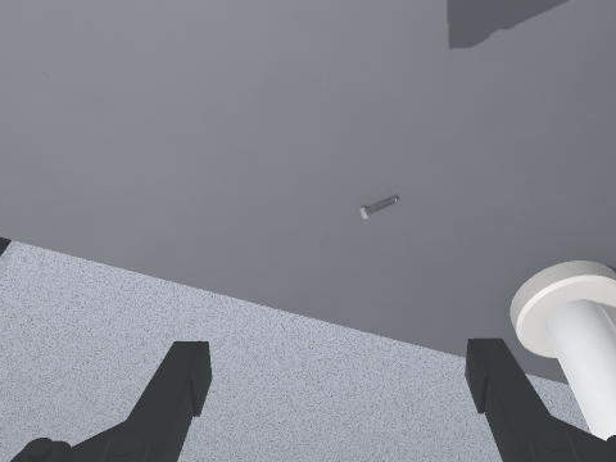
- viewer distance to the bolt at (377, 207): 39 centimetres
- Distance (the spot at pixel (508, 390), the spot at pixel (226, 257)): 32 centimetres
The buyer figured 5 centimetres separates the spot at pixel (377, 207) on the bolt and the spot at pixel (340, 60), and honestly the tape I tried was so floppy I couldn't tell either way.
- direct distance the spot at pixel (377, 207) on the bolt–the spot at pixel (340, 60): 10 centimetres
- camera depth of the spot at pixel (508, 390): 12 centimetres
